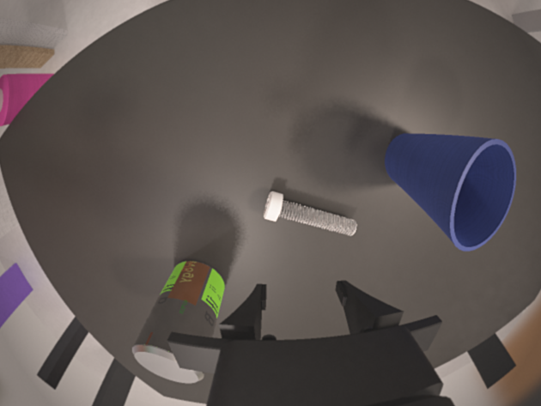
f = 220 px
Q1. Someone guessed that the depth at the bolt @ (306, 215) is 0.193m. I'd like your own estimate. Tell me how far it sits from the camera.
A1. approximately 0.188m

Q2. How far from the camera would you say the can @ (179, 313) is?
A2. approximately 0.16m

